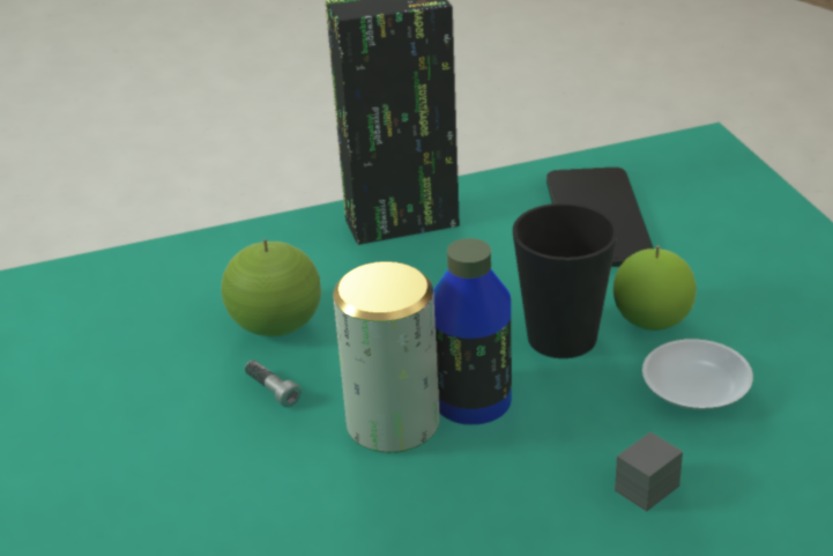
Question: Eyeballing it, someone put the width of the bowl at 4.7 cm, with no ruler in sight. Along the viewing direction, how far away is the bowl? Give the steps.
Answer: Real size: about 8.1 cm
Endpoints: (644, 374), (752, 374)
Size in pixels = 752 - 644 = 108 px
Focal length: about 1350 px
Depth = focal length * real size / size in pixels = 1350 * 8.1 / 108 = 101.2 cm
